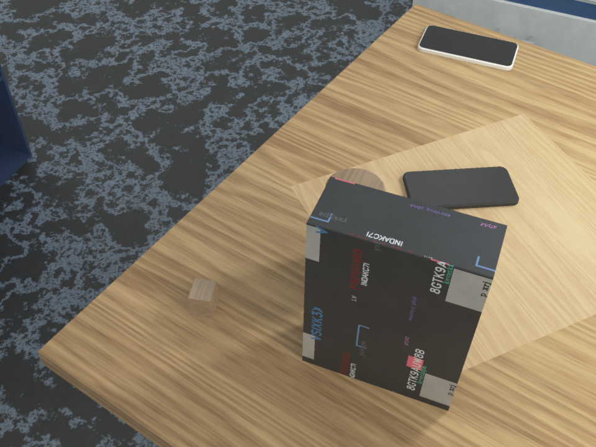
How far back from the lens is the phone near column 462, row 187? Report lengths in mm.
932 mm
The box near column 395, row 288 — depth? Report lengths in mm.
622 mm
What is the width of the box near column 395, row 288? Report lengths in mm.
157 mm
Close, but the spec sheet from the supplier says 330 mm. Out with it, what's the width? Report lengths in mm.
330 mm
